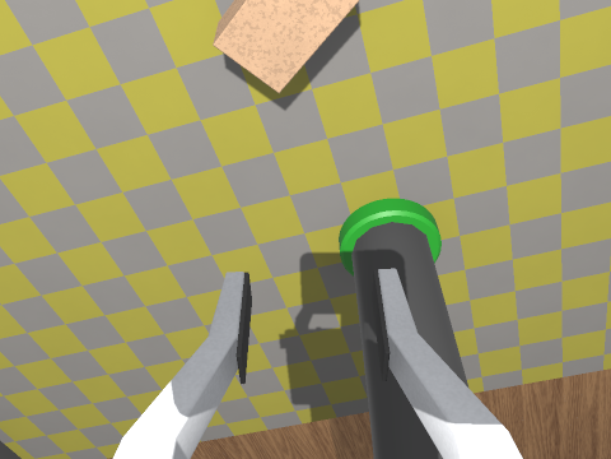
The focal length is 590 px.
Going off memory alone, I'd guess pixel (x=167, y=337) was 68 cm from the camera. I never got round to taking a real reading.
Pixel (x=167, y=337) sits 62 cm from the camera.
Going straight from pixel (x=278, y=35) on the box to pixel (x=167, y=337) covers 37 cm.
